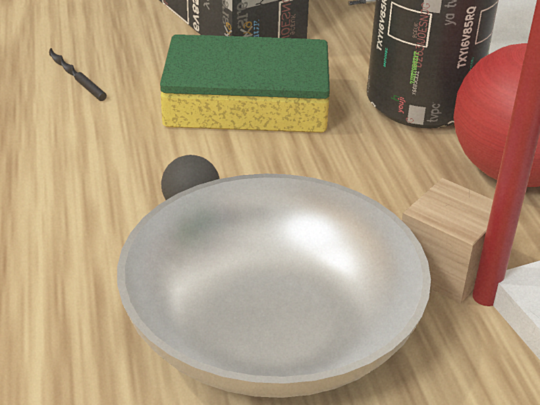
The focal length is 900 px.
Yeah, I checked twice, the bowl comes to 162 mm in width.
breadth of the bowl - 162 mm.
